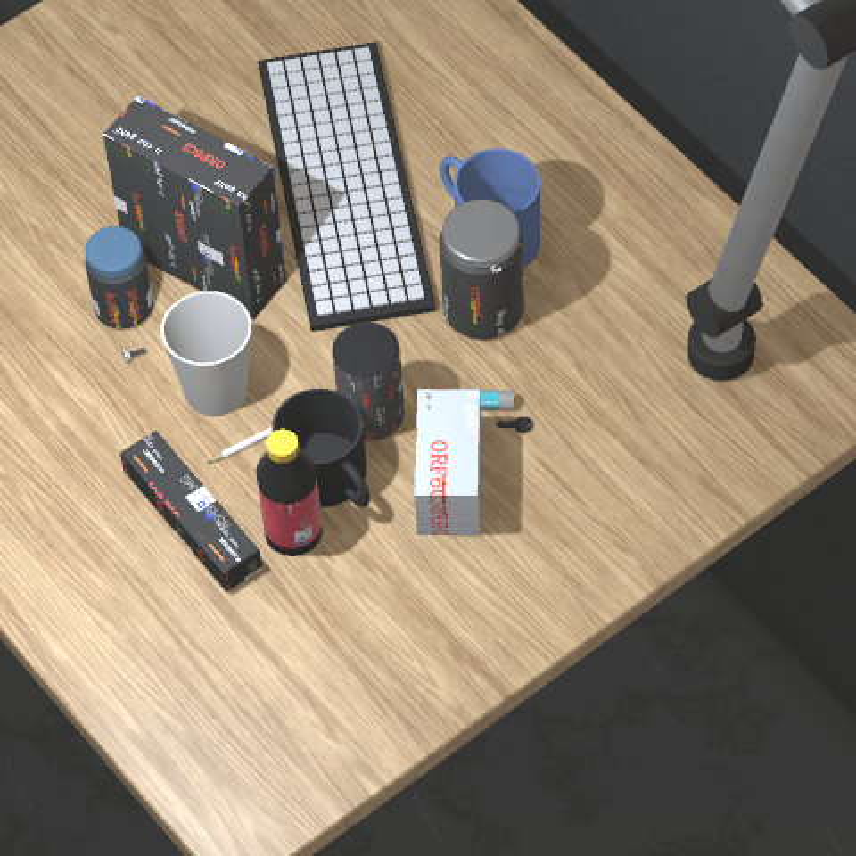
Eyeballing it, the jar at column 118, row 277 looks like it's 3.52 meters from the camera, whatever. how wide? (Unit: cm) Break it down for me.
Depth ≈ 338.7 cm
Opposite edges: (90, 283), (146, 271)
Span in the image = sqrt((146 - 90)^2 + (283 - 271)^2) = 57 px
Focal length ≈ 3360 px
True span = depth * span in the image / focal length = 338.7 * 57 / 3360 = 5.7 cm
